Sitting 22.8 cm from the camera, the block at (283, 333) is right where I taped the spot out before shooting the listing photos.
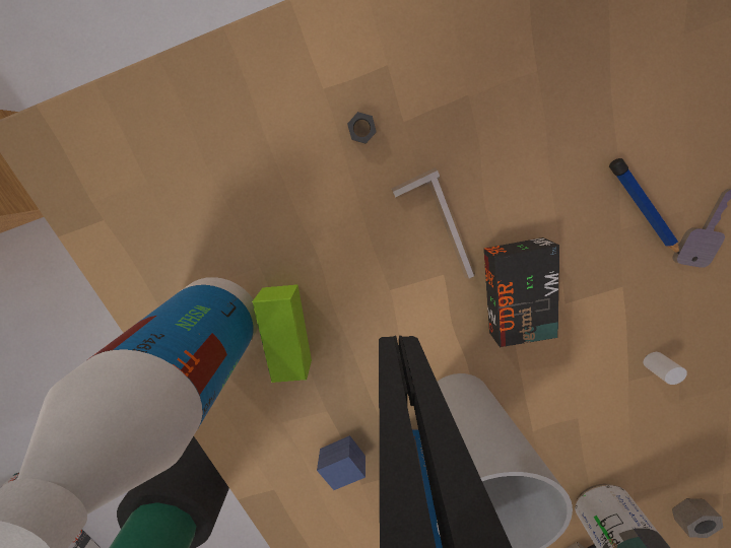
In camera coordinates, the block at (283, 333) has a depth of 22.8 cm.
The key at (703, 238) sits 22.8 cm from the camera.
